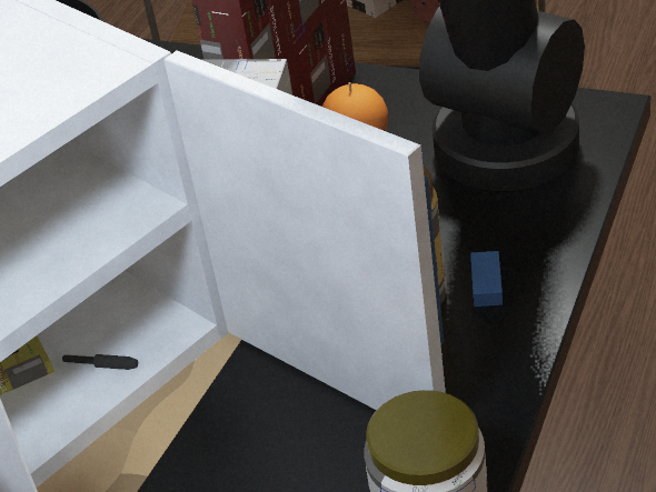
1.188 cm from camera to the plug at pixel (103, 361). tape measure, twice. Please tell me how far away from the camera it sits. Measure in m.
1.188 cm can't be right. It looks like about 1.188 meters.

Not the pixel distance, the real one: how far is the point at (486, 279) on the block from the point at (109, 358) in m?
0.329 meters.

